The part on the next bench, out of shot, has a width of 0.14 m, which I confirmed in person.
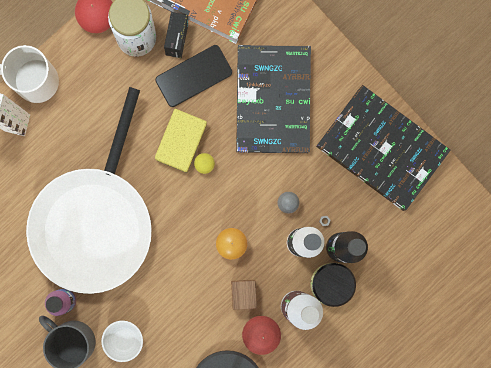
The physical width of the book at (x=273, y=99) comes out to 0.14 m.
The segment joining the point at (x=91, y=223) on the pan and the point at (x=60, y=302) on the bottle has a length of 0.18 m.
